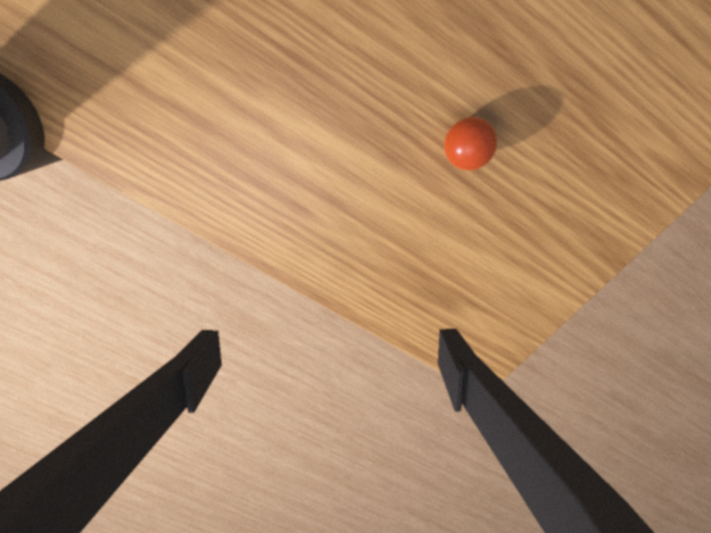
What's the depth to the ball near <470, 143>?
31.5 cm
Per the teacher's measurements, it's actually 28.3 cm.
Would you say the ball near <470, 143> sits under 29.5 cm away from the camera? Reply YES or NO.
YES
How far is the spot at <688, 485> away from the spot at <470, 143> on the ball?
168.9 cm
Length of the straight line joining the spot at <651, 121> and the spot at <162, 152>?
35.7 cm
